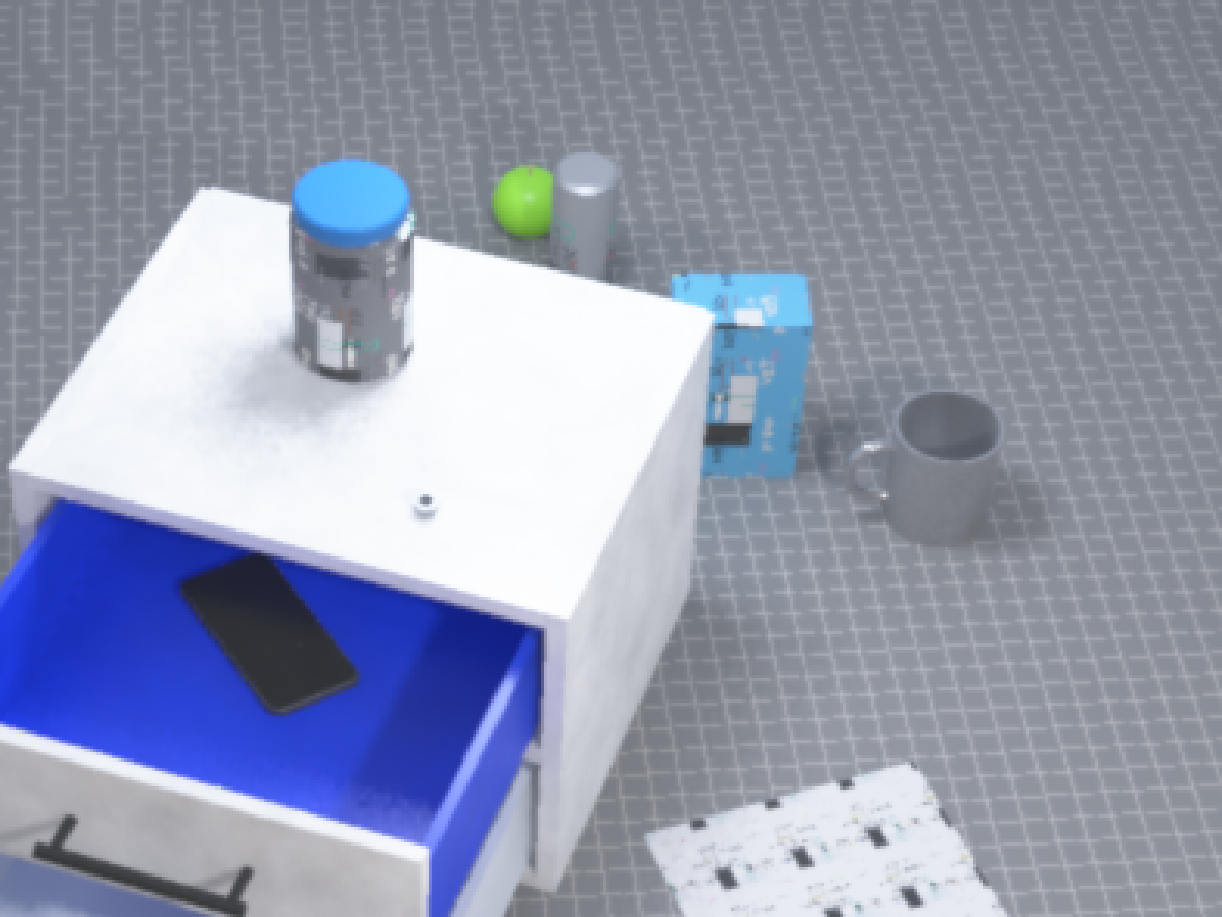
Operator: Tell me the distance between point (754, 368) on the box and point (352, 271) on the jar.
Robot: 0.44 m
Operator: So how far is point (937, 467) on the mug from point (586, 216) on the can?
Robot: 0.37 m
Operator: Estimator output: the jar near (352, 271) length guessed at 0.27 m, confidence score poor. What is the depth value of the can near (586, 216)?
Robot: 2.42 m
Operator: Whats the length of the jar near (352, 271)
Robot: 0.14 m
